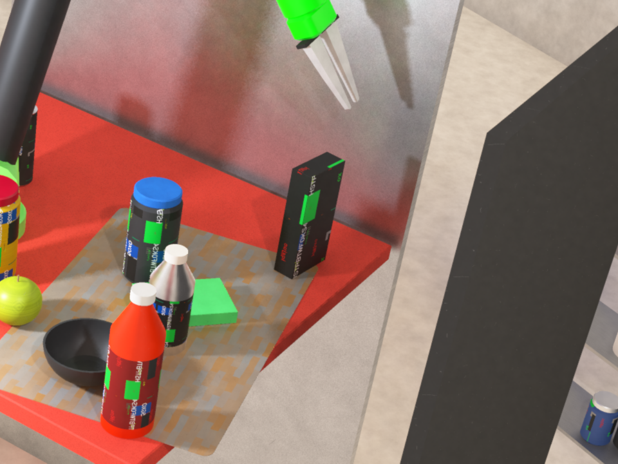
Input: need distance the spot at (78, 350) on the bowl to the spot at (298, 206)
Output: 0.4 metres.
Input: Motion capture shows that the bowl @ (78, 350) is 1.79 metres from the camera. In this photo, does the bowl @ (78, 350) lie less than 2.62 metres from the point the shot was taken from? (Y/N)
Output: Y.
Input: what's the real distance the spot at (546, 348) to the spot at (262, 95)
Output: 0.69 metres.
